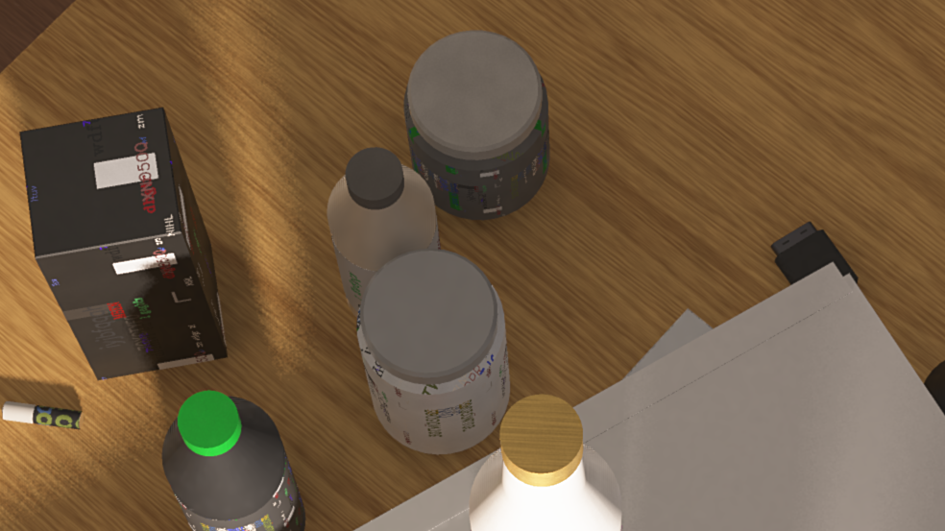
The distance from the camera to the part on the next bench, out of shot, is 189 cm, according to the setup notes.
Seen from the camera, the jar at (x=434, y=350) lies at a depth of 141 cm.
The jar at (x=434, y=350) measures 8 cm across.
